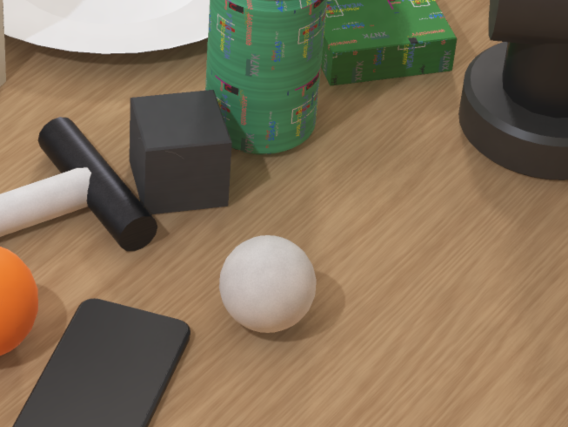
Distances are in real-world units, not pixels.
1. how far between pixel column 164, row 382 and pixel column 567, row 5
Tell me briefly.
Just about 34.1 cm.
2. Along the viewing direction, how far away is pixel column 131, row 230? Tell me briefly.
Around 119.2 cm.
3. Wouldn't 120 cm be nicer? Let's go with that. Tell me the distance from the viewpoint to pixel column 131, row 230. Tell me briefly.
Approximately 119.2 cm.
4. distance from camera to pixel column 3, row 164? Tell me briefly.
125.9 cm or so.
